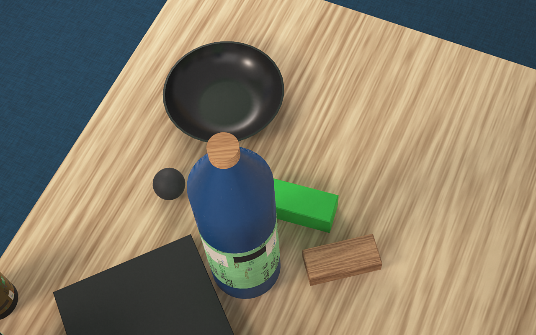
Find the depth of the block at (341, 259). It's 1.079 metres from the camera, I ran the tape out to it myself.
1.079 metres.
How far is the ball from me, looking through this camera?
Around 1.126 metres.
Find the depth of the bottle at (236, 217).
Around 0.85 metres.
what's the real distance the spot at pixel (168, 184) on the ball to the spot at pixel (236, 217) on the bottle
Around 0.299 metres.
